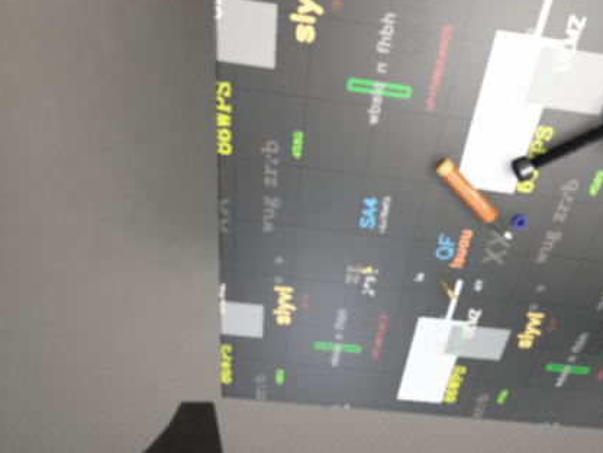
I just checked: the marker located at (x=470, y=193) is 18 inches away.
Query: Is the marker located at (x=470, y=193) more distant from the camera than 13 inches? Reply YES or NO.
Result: YES
